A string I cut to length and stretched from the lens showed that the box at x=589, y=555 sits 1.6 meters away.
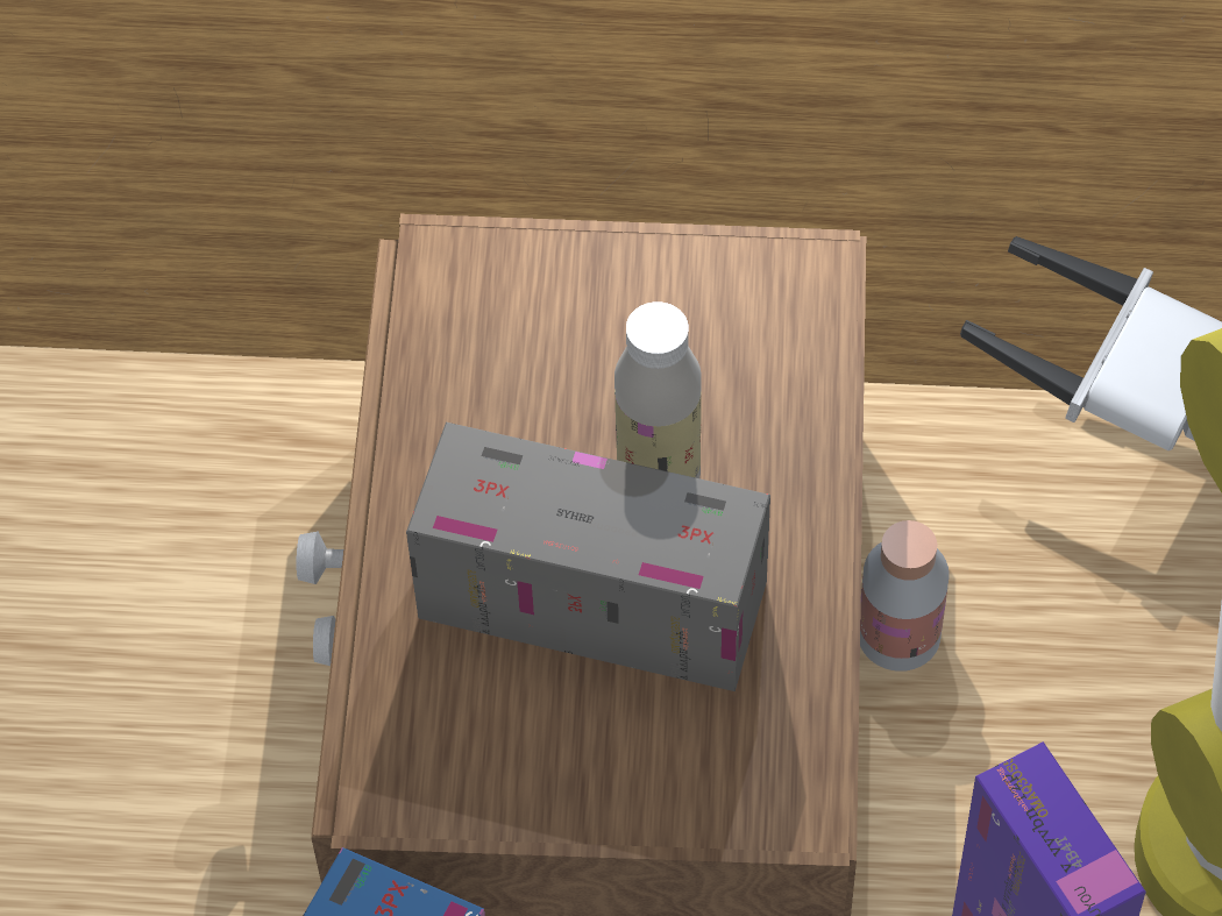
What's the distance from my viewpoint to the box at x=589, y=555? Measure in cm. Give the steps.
Distance from the camera: about 160.0 cm (as stated)
Answer: 160.0 cm
